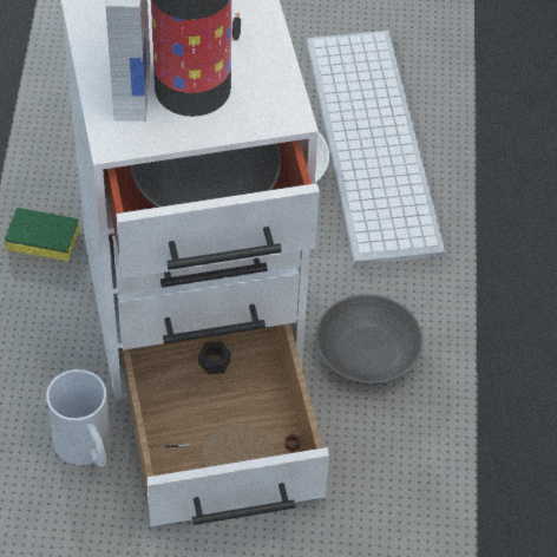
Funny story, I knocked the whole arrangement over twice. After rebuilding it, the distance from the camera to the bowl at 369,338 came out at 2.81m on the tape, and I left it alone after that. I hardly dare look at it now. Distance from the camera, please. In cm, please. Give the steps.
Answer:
Distance from the camera: about 281.0 cm (as stated)
No estimate is needed, so the answer is 281.0 cm.
